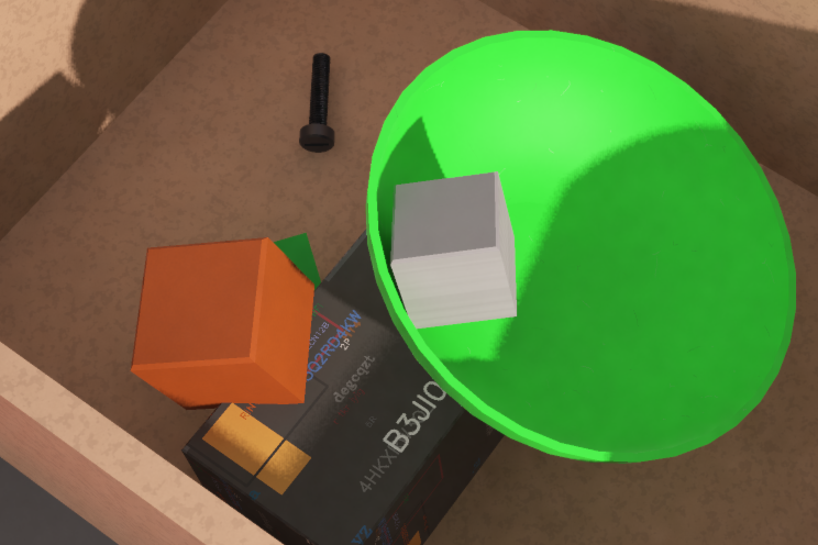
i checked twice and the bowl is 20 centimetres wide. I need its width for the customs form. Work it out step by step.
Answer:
Actual size = 20.0 cm, as given
There's nothing to calculate: the width is 20.0 cm.
